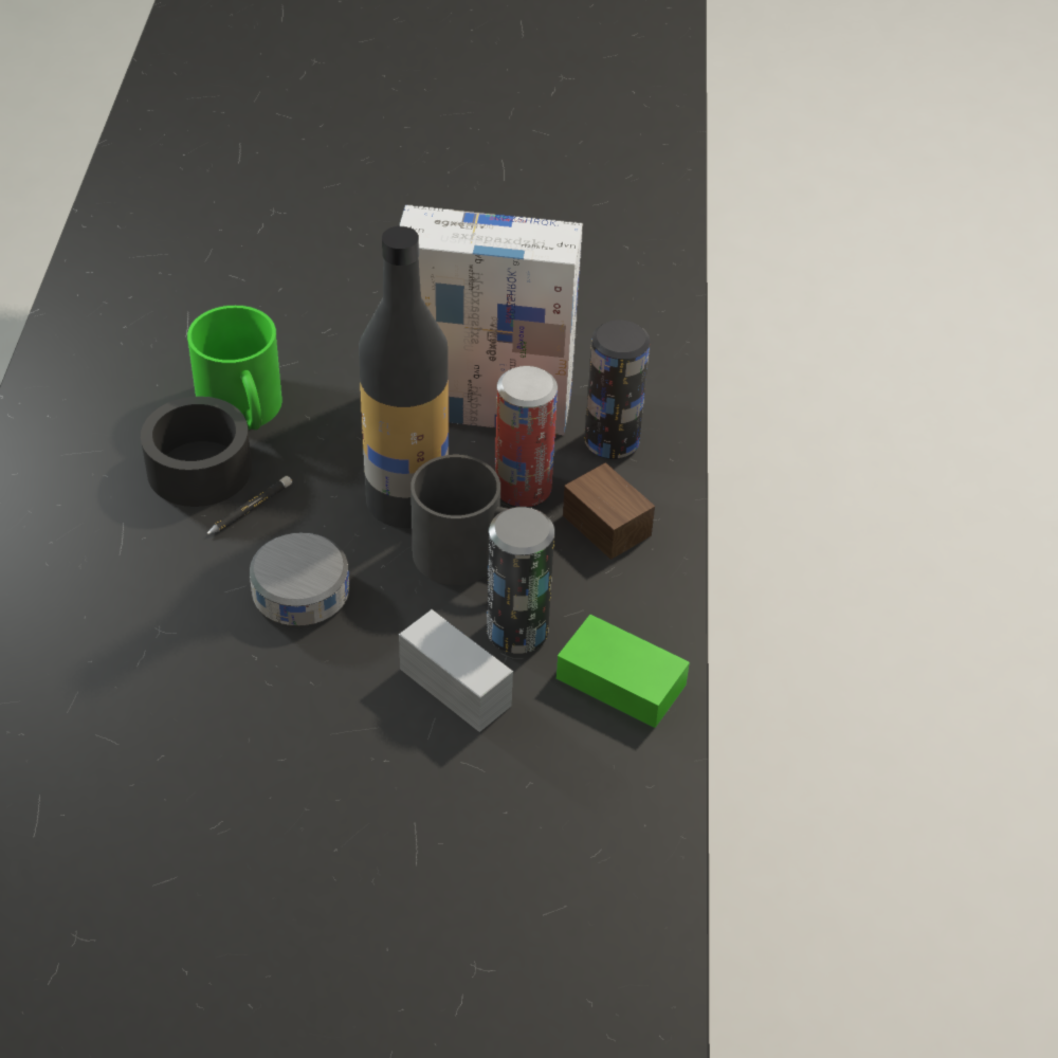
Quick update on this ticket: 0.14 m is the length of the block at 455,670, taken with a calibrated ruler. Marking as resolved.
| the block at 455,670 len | 0.14 m |
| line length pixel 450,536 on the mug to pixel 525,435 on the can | 0.16 m |
